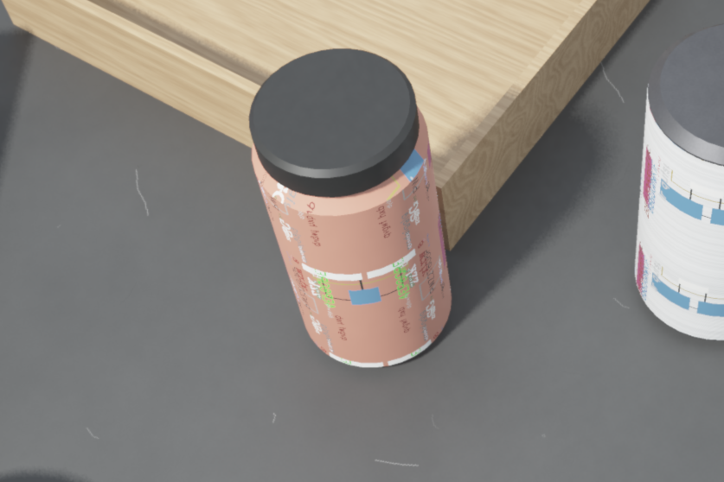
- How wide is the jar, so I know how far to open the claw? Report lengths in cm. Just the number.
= 6
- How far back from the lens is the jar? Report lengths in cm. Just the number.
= 44.9
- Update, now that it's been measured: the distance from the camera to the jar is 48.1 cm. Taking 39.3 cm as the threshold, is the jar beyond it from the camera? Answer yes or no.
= yes
